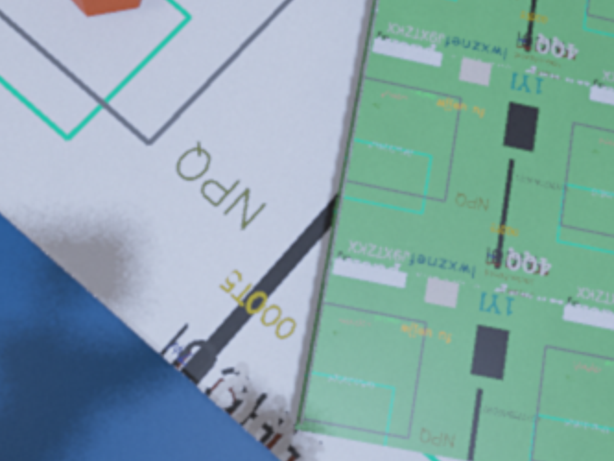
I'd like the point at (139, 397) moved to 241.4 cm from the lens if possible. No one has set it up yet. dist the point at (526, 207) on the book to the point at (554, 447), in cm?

9.3 cm

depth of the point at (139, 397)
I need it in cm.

110.5 cm

